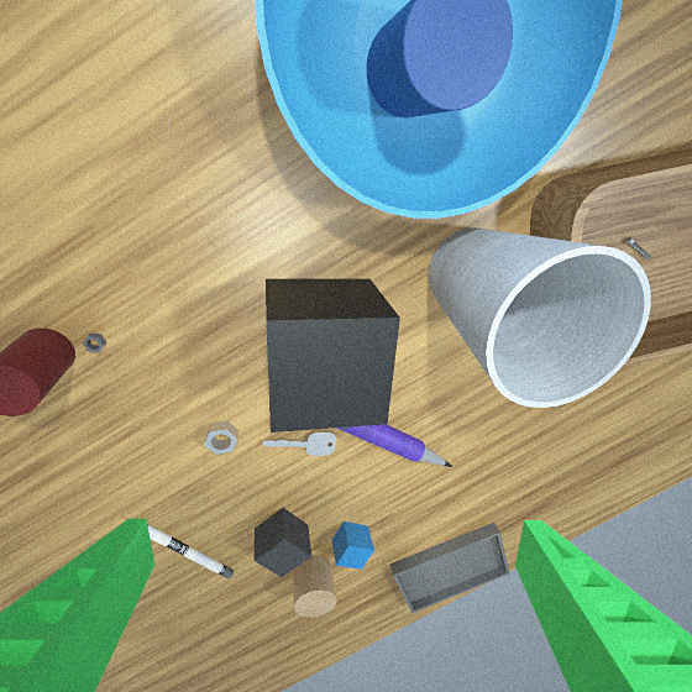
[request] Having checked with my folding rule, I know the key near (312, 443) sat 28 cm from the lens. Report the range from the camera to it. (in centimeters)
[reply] 28 cm.
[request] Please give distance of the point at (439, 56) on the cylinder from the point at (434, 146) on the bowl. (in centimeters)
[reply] 6.4 cm.
